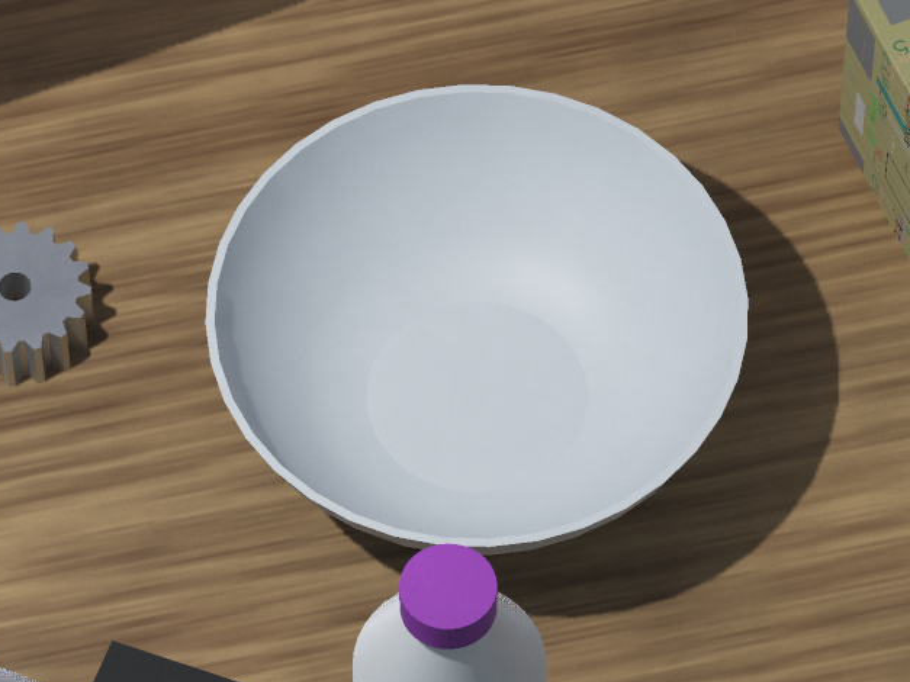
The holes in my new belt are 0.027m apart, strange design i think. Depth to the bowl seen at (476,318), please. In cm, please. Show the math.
Actual span ≈ 17.3 cm
Edges: (295, 488), (658, 145)
Span in pixels = √((658 - 295)² + (488 - 145)²) = 499 px
Focal length ≈ 6370 px
Depth = focal length · actual span / span in pixels = 6370 · 17.3 / 499 = 220.8 cm
